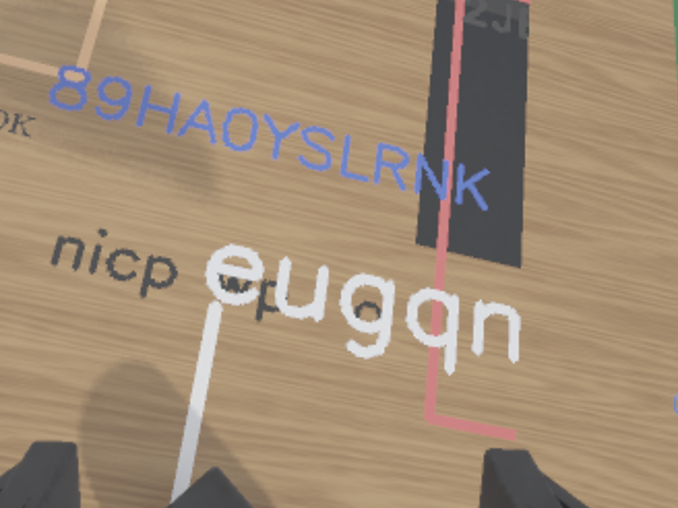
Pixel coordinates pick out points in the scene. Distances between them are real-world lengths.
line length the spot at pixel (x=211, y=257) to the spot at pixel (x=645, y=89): 178 mm
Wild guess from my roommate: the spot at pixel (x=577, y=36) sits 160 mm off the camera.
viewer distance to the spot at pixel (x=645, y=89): 303 mm
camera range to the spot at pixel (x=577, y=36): 304 mm
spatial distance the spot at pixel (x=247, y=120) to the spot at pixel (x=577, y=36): 135 mm
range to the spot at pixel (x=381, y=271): 244 mm
